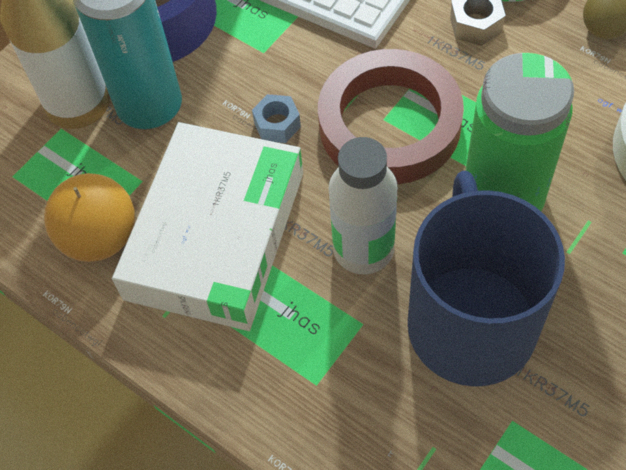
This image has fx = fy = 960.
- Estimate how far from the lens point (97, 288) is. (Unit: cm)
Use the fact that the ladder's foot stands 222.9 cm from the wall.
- 68.2 cm
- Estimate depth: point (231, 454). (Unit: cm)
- 61.8 cm
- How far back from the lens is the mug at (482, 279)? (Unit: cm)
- 66.5 cm
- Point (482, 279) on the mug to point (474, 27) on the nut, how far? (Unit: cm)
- 21.4 cm
